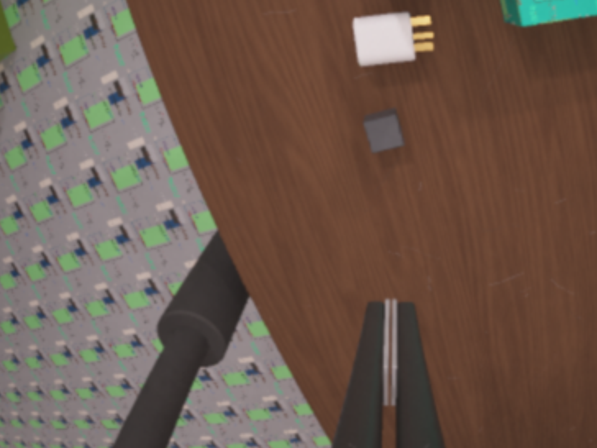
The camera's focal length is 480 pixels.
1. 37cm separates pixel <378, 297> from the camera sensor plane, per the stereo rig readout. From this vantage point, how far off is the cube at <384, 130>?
approx. 29cm
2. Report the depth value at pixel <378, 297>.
37cm
